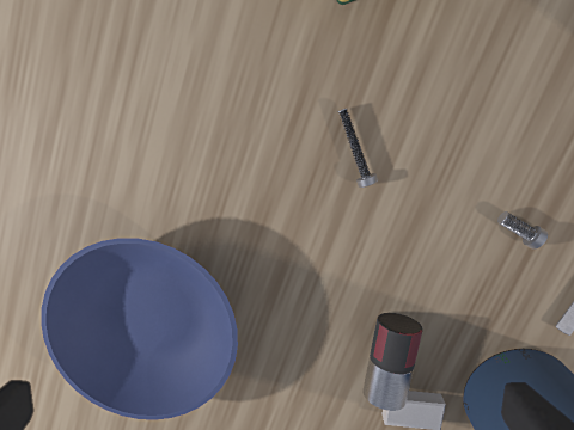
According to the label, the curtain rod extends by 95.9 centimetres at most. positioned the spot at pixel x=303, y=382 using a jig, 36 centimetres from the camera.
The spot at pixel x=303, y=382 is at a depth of 36 centimetres.
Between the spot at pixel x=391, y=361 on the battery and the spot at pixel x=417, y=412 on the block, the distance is 6.4 centimetres.
